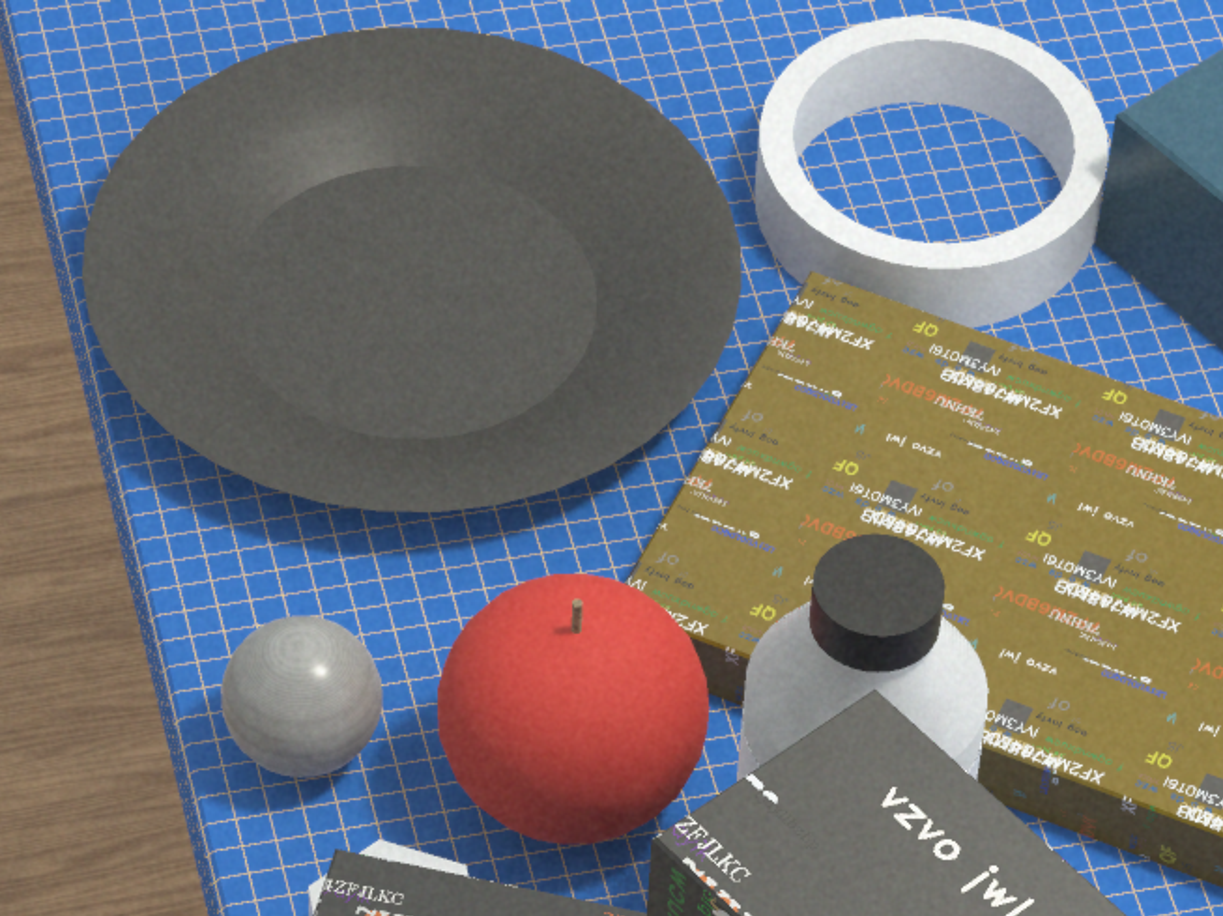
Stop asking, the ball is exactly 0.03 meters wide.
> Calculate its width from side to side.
0.03 meters wide.
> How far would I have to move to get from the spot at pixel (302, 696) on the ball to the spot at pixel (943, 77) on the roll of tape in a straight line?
It comes to 0.23 meters.
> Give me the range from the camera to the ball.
The depth is 0.97 meters.
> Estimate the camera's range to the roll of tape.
The camera is 1.1 meters from the roll of tape.
